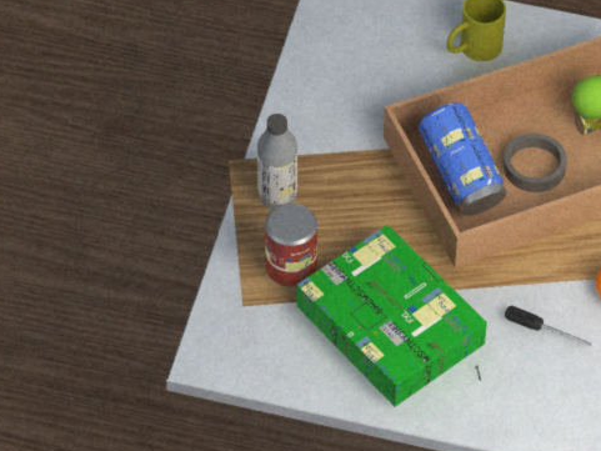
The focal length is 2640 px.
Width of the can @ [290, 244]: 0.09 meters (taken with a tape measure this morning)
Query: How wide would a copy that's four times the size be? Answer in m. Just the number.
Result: 0.36
